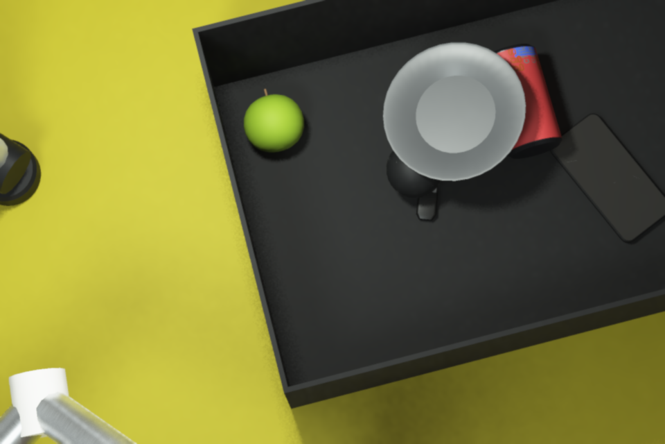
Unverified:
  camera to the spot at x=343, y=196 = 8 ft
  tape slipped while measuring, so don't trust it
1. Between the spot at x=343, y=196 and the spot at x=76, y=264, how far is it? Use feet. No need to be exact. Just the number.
1
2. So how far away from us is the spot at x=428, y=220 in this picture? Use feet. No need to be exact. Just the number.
6
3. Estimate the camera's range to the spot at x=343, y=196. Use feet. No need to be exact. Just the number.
6
